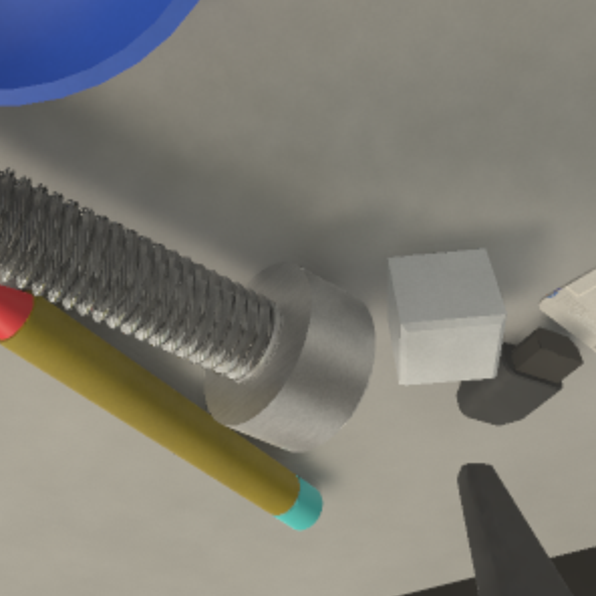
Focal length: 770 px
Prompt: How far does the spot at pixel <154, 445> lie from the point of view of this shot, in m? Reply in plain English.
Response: Somewhere near 0.235 metres.

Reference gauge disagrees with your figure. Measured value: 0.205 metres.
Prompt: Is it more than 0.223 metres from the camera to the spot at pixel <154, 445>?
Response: Nope.

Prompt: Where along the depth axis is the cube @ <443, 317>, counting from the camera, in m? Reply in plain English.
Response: 0.144 metres from the camera.

